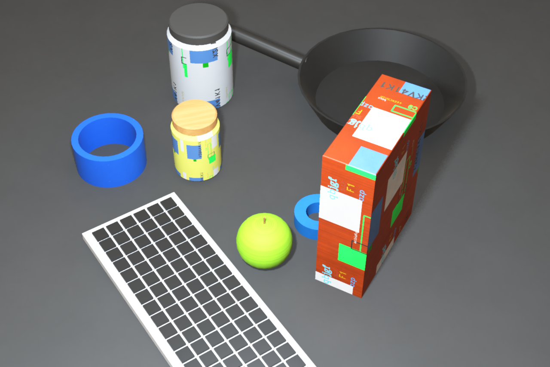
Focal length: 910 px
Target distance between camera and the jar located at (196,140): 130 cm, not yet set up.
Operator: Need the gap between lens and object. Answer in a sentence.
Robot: The jar located at (196,140) has a depth from the camera of 114.3 cm.
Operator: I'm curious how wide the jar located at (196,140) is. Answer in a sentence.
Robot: Edge to edge, the jar located at (196,140) spans 6.1 cm.
